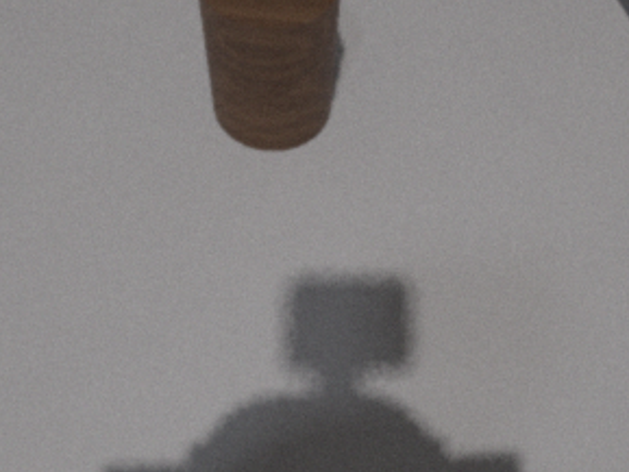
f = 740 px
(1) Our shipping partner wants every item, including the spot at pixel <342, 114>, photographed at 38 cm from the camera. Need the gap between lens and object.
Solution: 27.6 cm
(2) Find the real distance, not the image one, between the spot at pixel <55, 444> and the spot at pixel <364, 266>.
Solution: 10.6 cm
